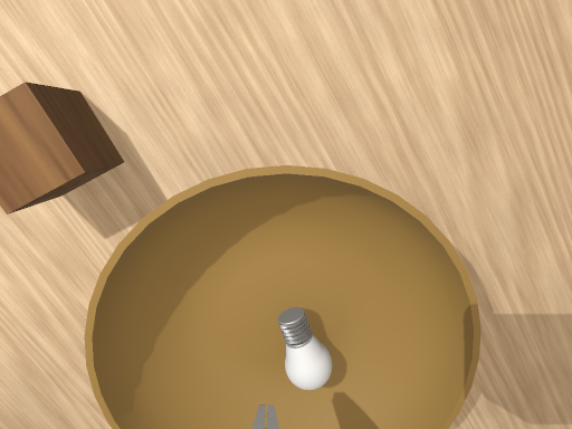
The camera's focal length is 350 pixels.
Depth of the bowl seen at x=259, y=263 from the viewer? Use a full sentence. The camera depth at the bowl seen at x=259, y=263 is 173 mm.
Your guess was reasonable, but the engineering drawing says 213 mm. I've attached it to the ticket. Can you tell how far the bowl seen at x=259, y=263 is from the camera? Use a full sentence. Seen from the camera, the bowl seen at x=259, y=263 lies at a depth of 213 mm.
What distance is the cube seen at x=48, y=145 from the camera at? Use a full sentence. The distance from the camera to the cube seen at x=48, y=145 is 155 mm.
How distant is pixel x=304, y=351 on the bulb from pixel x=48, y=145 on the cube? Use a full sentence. As the crow flies, pixel x=48, y=145 on the cube to pixel x=304, y=351 on the bulb is 167 mm.
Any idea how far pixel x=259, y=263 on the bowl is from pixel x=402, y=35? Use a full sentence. As the crow flies, pixel x=259, y=263 on the bowl to pixel x=402, y=35 is 152 mm.
